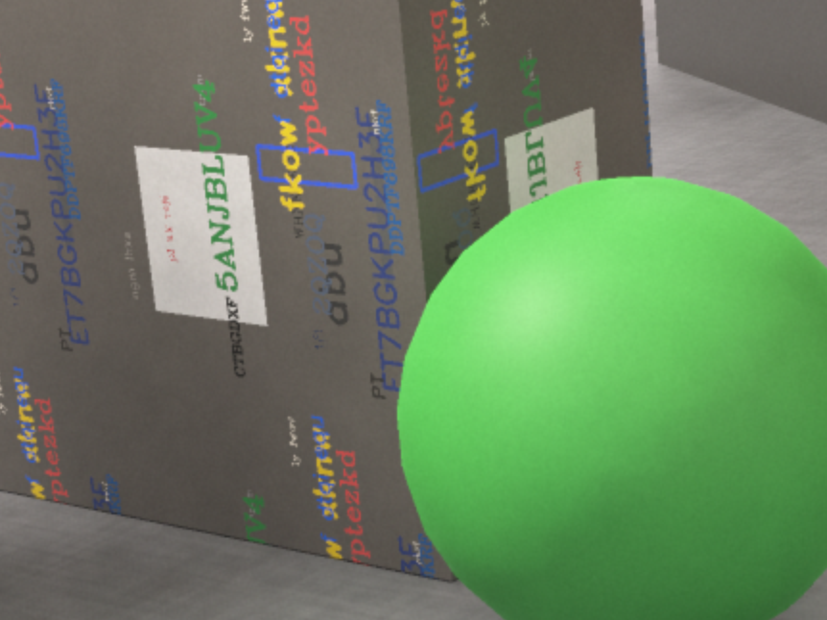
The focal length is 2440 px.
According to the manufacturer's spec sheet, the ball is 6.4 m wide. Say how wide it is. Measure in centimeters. About 6.4 cm, going by the photo. Is 6.4 m a typo?
